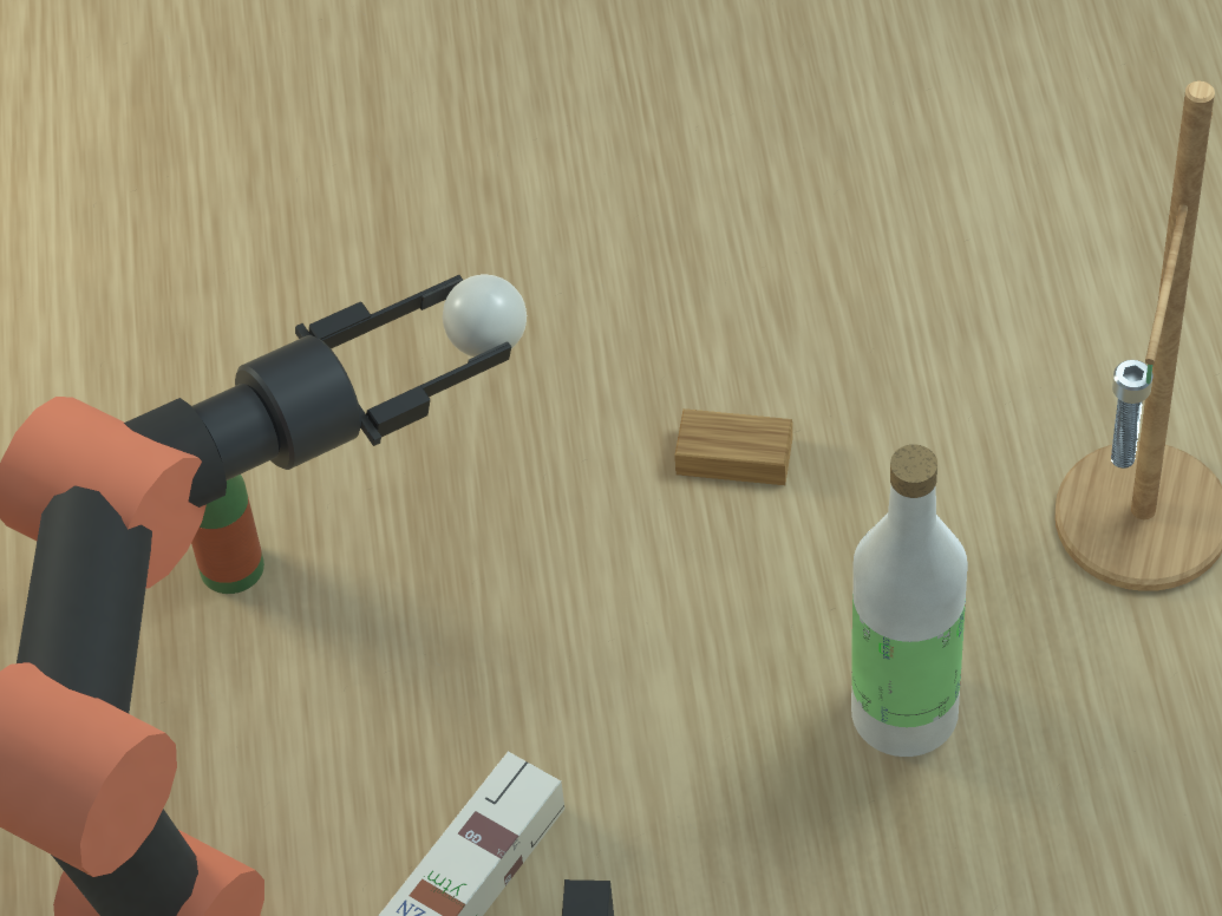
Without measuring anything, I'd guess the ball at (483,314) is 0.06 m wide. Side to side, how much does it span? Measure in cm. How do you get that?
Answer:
Distance: about 220.3 cm
Opposite edges: (442, 322), (524, 305)
Apparent span = sqrt((524 - 442)^2 + (322 - 305)^2) = 84 px
Focal length: about 3290 px
True span = distance * apparent span / focal length = 220.3 * 84 / 3290 = 5.6 cm
